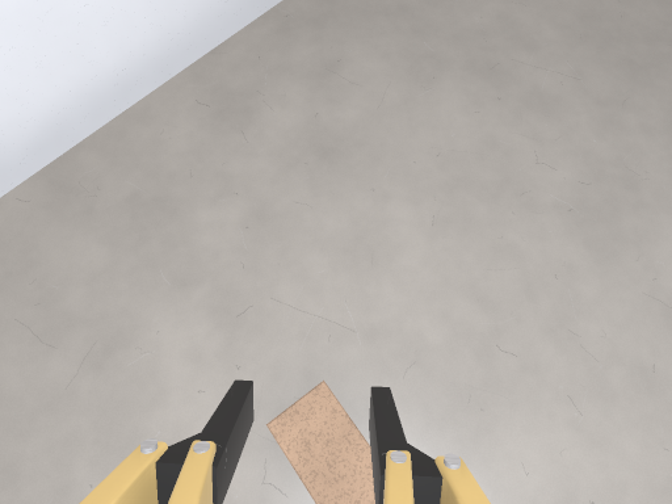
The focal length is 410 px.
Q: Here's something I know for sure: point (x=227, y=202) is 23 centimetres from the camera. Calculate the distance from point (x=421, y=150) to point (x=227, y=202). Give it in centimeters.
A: 11.9
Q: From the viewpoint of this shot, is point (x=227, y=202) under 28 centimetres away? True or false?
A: True.
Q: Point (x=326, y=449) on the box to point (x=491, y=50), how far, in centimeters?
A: 27.1
